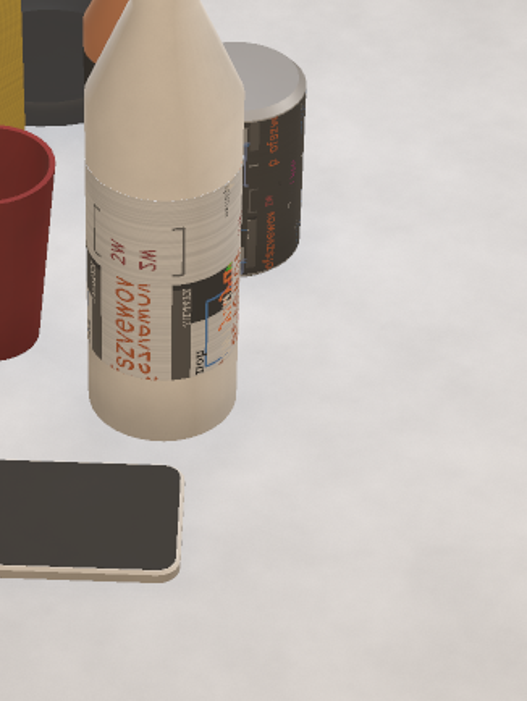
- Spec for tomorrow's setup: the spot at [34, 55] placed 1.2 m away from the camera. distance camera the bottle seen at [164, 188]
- 1.21 m
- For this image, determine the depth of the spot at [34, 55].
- 1.57 m
